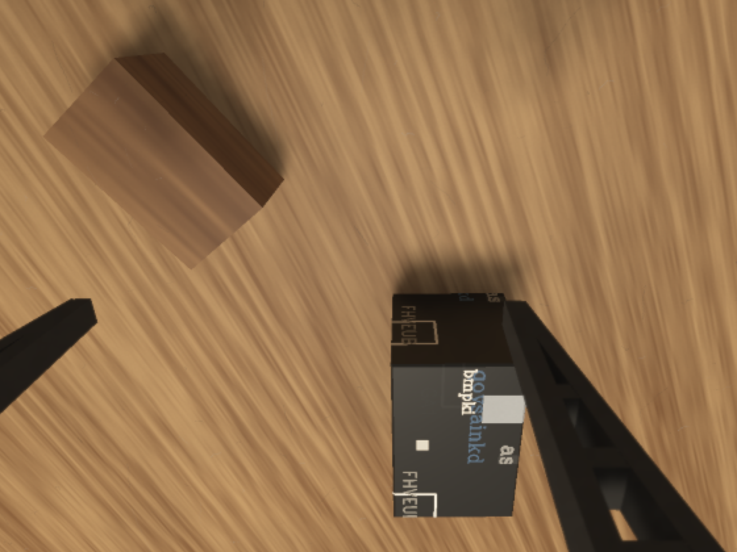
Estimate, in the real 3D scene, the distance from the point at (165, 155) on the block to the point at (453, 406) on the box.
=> 119 mm
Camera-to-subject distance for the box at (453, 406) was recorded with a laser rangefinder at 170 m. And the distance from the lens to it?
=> About 169 mm, going by the photo. Is 170 m a typo?
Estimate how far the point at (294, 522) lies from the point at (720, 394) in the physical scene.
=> 215 mm
